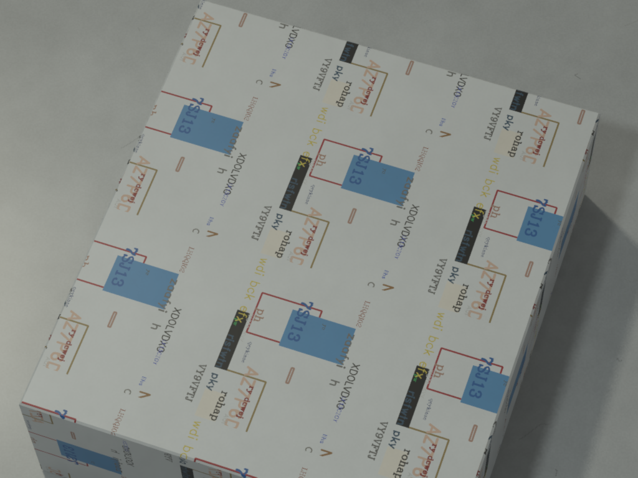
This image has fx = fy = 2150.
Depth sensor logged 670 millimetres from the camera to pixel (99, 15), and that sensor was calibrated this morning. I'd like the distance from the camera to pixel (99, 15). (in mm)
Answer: 670
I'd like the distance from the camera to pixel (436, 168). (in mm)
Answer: 589
